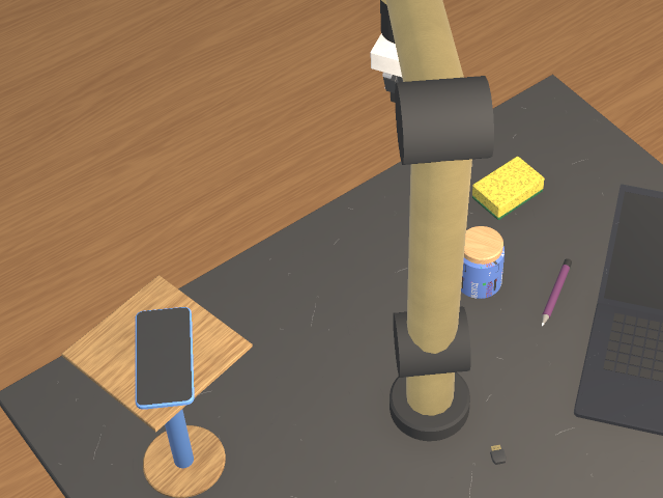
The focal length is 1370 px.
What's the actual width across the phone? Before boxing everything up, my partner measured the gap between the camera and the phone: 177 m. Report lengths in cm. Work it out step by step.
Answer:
177 m can't be right, so I'll go by the picture.
Depth ≈ 177.1 cm
Endpoints: (134, 359), (191, 357)
Apparent span = √((191 − 134)² + (359 − 357)²) = 57 px
Physical span = depth × apparent span ÷ focal length = 177.1 × 57 ÷ 1370 = 7.4 cm
